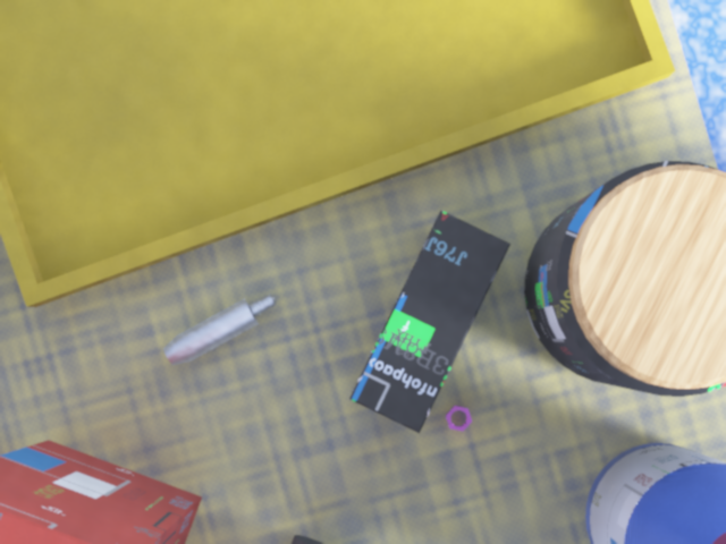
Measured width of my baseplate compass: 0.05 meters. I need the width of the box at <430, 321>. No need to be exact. The width across the box at <430, 321> works out to 0.03 meters.
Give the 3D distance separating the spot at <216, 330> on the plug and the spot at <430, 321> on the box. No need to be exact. The direct distance between the spot at <216, 330> on the plug and the spot at <430, 321> on the box works out to 0.11 meters.
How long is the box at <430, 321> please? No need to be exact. The true length of the box at <430, 321>, not its pixel size, is 0.08 meters.
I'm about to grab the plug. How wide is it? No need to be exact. The width of the plug is 0.01 meters.
